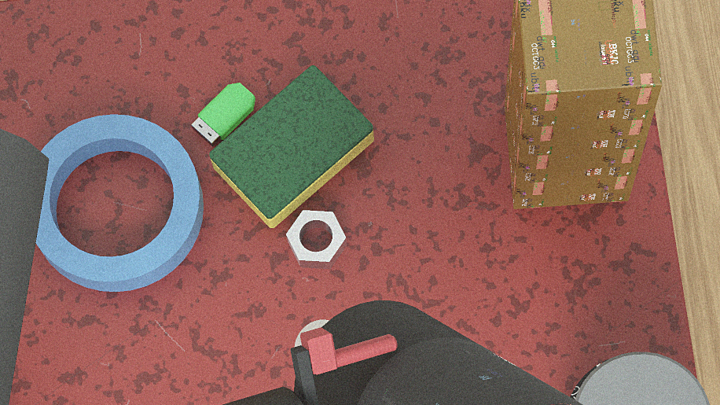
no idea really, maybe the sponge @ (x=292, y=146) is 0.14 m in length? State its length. About 0.09 m.
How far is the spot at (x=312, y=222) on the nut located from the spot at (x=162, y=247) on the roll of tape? Close to 0.09 m.
